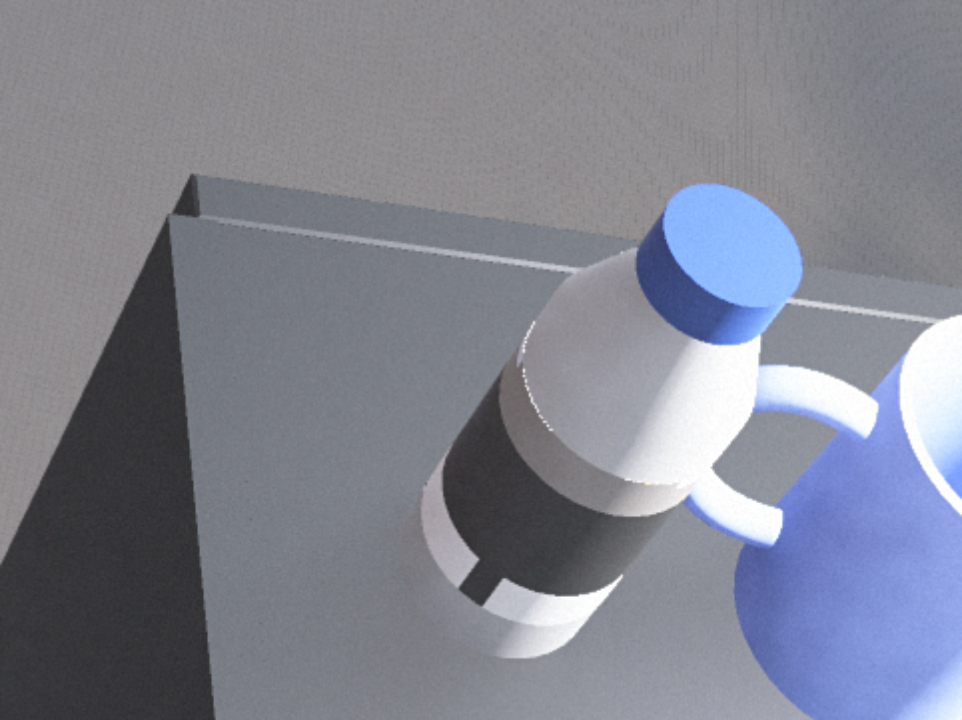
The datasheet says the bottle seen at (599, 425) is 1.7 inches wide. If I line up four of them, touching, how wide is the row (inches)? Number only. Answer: 6.8
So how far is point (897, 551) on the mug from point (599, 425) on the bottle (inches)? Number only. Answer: 3.2
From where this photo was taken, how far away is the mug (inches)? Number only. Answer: 21.4
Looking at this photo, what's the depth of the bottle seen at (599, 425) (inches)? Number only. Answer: 19.6
